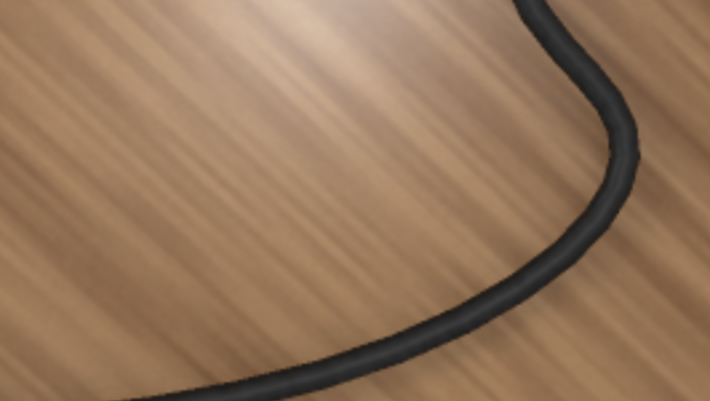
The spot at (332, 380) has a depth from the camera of 209 millimeters.
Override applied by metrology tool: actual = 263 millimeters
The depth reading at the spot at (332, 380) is 263 millimeters.
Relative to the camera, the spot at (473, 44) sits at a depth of 263 millimeters.
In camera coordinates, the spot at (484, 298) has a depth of 263 millimeters.
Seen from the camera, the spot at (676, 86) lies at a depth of 266 millimeters.
